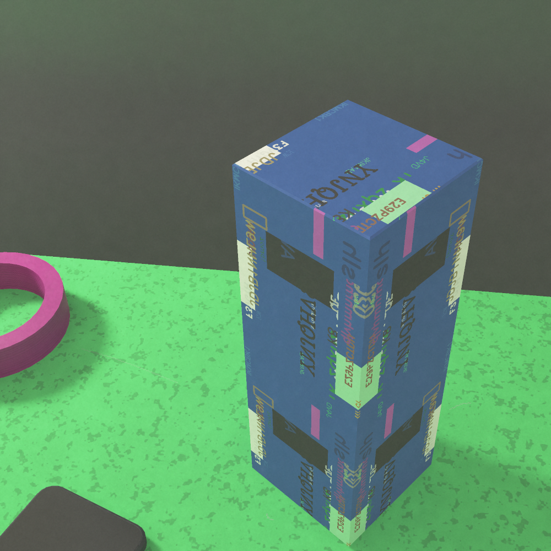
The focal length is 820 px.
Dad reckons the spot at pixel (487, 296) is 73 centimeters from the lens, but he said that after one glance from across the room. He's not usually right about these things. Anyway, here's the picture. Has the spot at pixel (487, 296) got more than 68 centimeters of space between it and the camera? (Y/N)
N
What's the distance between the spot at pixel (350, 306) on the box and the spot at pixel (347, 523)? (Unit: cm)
15 centimeters
